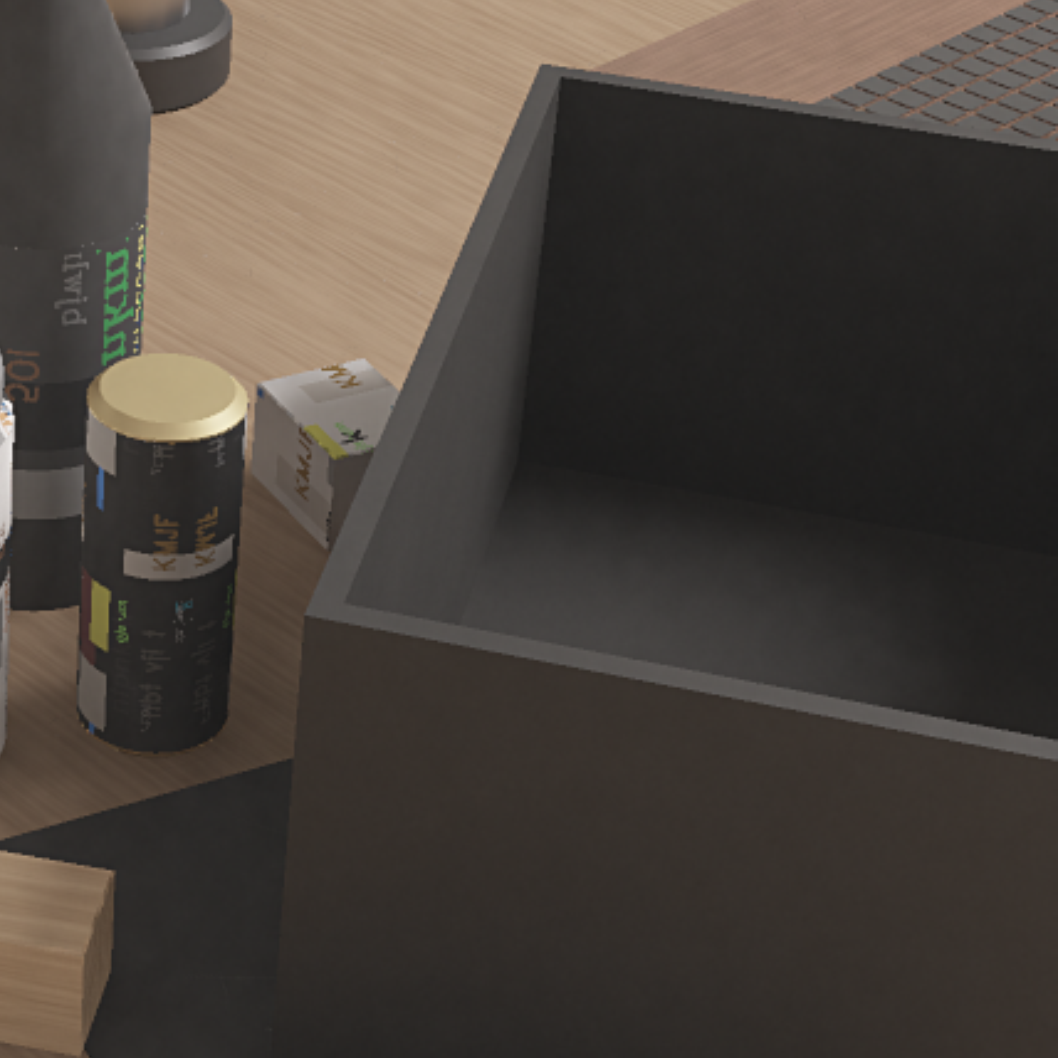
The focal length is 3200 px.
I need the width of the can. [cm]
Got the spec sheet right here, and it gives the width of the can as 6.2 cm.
6.2 cm.

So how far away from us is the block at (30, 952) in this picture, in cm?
115.4 cm.

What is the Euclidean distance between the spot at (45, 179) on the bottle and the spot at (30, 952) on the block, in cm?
33 cm.

